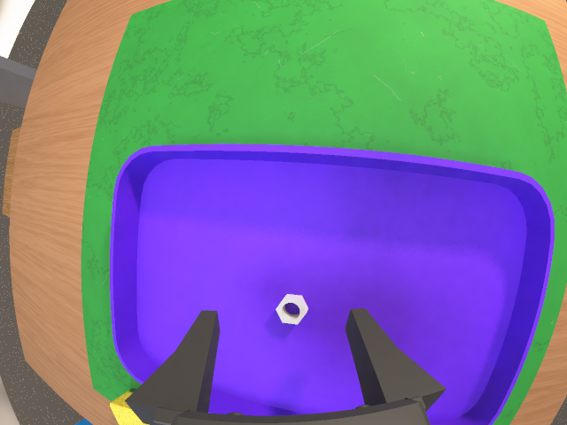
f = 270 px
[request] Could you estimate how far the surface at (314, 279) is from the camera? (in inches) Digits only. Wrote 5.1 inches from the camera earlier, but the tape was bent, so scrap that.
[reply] 6.1
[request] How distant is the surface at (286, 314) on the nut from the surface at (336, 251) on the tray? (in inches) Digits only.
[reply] 1.9
